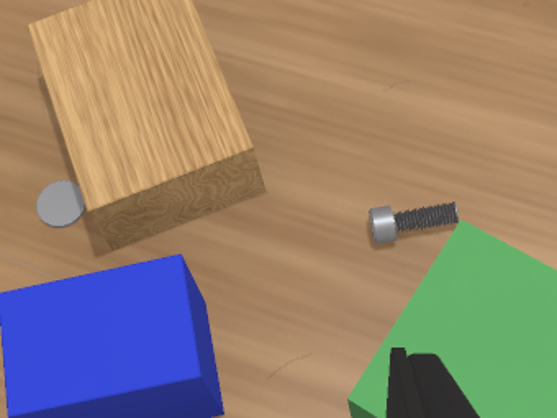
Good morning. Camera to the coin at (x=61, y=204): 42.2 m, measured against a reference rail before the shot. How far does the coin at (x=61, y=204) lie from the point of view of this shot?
About 42.2 cm, going by the photo. Is 42.2 m a typo?
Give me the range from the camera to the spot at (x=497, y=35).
43.2 cm from the camera.
